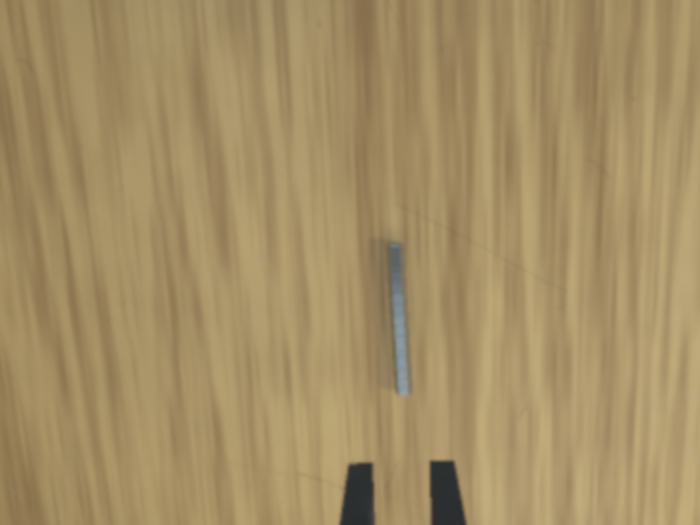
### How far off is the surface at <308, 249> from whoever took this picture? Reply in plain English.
The range from the camera to the surface at <308, 249> is 11.6 inches.

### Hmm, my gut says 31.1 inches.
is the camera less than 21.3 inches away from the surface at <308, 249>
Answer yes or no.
Yes.

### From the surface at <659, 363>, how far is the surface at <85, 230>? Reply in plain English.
Taking depth into account, the surface at <659, 363> and the surface at <85, 230> are 11.2 inches apart.

